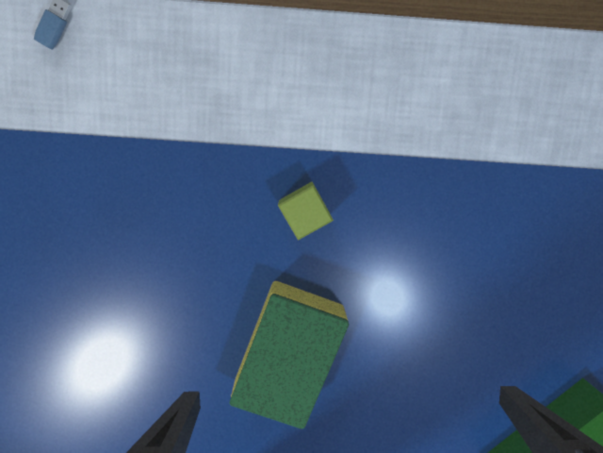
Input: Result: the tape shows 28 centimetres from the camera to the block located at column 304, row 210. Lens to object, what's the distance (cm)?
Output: The distance from the camera to the block located at column 304, row 210 is 28 centimetres.
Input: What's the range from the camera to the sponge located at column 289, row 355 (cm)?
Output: The depth of the sponge located at column 289, row 355 is 29.4 centimetres.
